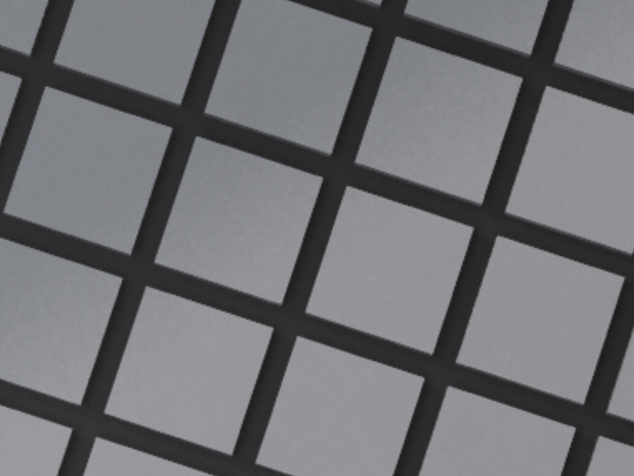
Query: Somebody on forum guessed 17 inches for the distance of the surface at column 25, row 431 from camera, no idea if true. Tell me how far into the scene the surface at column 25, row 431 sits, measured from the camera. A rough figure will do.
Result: 30 inches.
